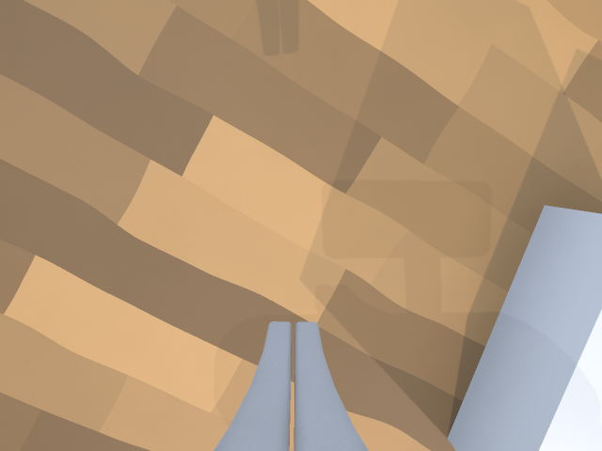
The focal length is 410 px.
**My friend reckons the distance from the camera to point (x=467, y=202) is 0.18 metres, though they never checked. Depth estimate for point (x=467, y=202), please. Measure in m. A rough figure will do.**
It's roughly 0.19 metres from the lens.

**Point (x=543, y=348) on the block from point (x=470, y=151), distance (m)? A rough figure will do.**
It's about 0.09 metres.

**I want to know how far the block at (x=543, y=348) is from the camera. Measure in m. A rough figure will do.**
0.17 metres, roughly.

